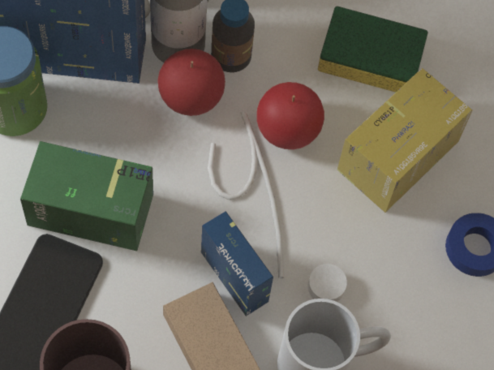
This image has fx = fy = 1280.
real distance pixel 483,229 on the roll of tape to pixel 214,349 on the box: 0.31 metres
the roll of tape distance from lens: 1.33 metres
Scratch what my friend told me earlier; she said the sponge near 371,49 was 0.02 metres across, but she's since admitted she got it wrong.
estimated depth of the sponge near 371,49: 1.4 metres
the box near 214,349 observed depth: 1.24 metres
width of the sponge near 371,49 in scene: 0.11 metres
